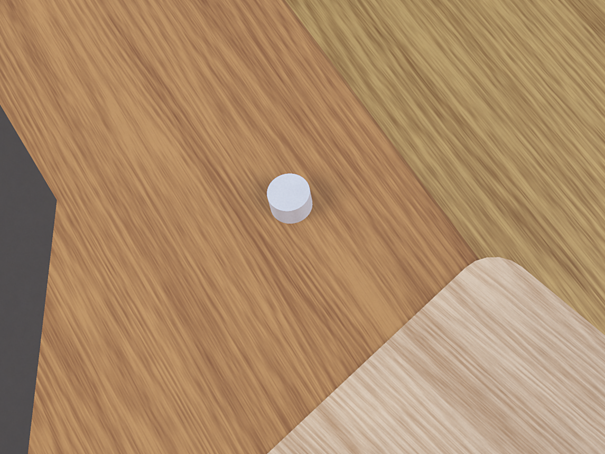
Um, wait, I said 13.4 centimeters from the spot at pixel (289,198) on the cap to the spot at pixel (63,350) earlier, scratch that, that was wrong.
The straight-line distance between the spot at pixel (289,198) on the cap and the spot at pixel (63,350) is 11.8 centimeters.
